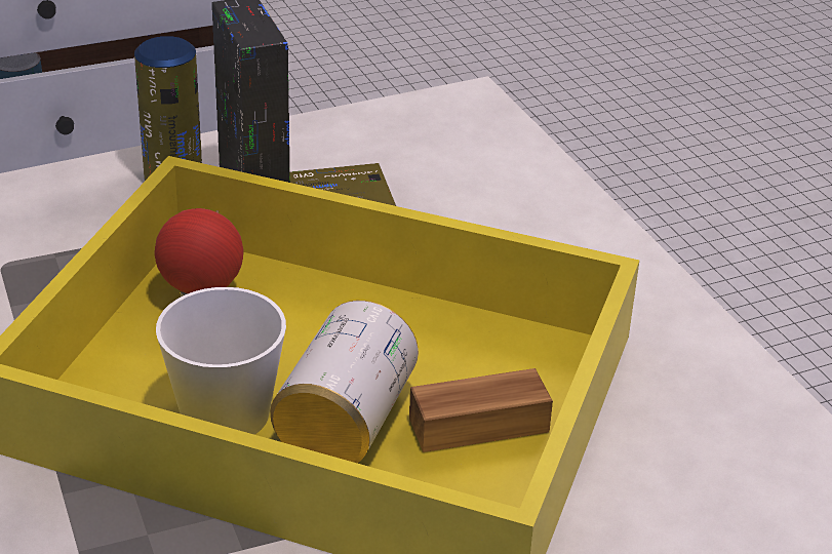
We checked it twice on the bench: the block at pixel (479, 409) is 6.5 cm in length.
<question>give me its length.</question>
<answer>6.5 cm</answer>
